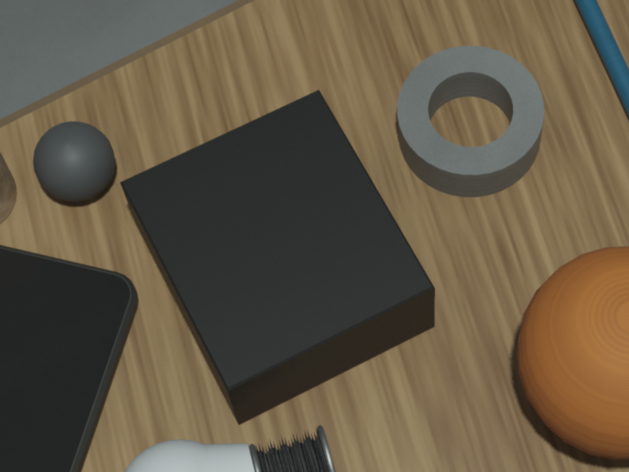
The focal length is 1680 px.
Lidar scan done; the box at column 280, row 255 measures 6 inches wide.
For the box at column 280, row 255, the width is 6 inches.
